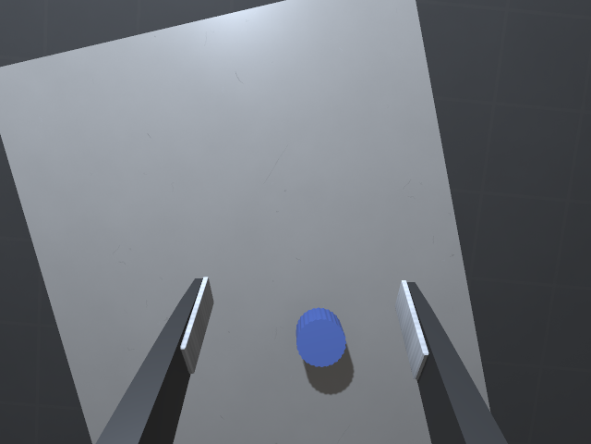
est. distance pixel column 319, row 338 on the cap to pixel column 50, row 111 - 9.1 in.
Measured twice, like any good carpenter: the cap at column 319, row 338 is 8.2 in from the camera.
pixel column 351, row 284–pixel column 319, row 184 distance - 2.7 in.
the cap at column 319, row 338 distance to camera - 8.2 in.
